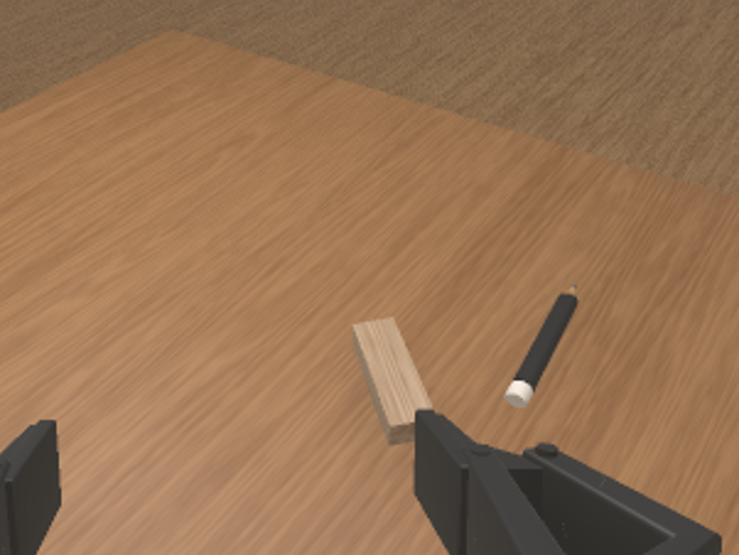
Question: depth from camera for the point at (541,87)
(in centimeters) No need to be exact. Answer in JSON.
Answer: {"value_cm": 276}

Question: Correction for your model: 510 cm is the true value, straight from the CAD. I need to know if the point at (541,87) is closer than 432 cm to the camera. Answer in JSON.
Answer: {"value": false}

